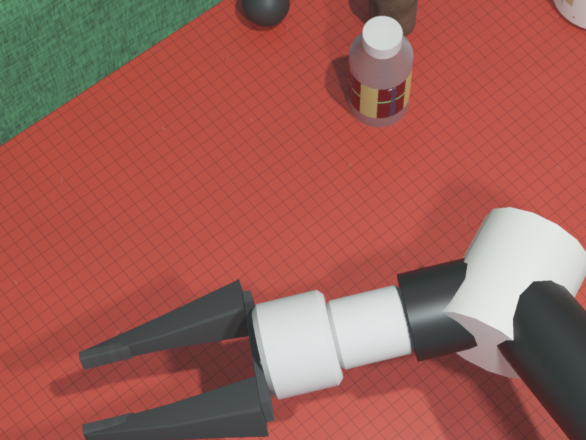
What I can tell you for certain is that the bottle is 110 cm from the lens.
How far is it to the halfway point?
55 cm
